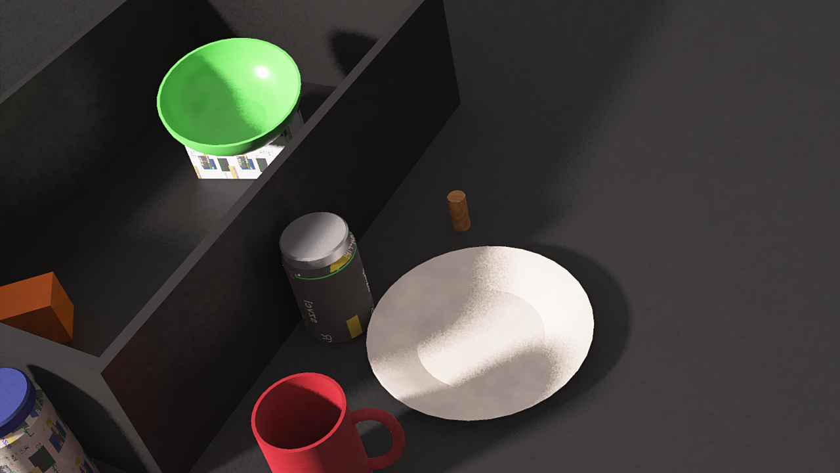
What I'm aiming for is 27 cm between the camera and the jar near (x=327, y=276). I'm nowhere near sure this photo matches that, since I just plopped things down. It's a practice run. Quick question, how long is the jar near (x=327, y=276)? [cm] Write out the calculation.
Depth ≈ 94.2 cm
Edges: (307, 214), (345, 340)
Apparent size = √((345 − 307)² + (340 − 214)²) = 132 px
Focal length ≈ 970 px
Actual size = depth × apparent size / focal length = 94.2 × 132 / 970 = 12.8 cm
